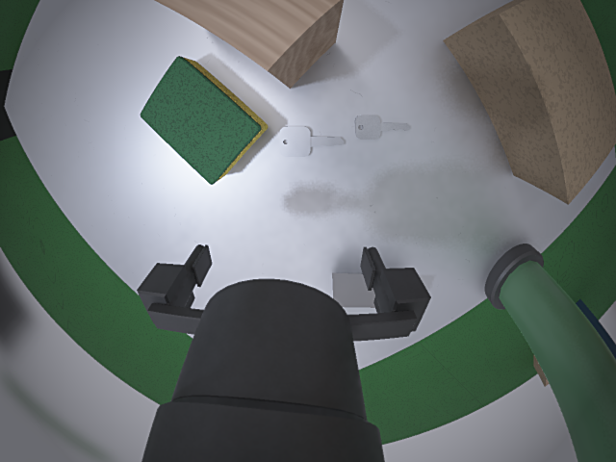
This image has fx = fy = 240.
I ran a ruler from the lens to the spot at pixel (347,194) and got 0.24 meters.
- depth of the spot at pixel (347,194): 0.24 meters
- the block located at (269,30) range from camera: 0.097 meters
